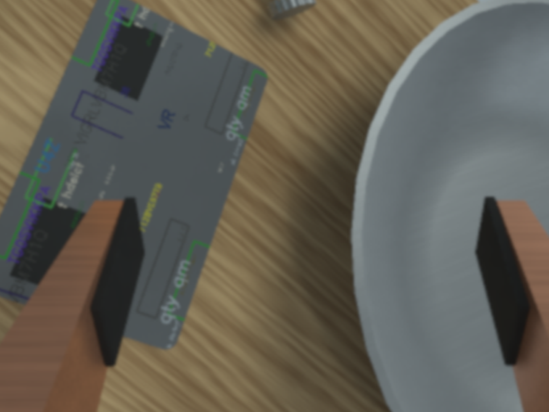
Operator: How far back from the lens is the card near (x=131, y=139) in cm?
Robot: Measured from the camera, the card near (x=131, y=139) is 20.2 cm away.
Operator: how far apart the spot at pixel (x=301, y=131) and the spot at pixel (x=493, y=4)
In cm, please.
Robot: Measured in 3D, the distance from the spot at pixel (x=301, y=131) to the spot at pixel (x=493, y=4) is 7.2 cm.
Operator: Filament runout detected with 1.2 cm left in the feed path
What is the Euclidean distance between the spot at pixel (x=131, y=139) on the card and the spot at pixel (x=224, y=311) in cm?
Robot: The 3D distance between the spot at pixel (x=131, y=139) on the card and the spot at pixel (x=224, y=311) comes to 5.4 cm.
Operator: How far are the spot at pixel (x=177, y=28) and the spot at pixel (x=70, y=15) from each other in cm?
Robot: The spot at pixel (x=177, y=28) and the spot at pixel (x=70, y=15) are 3 cm apart.
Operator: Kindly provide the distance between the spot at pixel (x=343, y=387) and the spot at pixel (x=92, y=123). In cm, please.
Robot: The straight-line distance between the spot at pixel (x=343, y=387) and the spot at pixel (x=92, y=123) is 10.6 cm.
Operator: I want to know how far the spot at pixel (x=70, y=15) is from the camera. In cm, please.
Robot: Seen from the camera, the spot at pixel (x=70, y=15) lies at a depth of 19.9 cm.
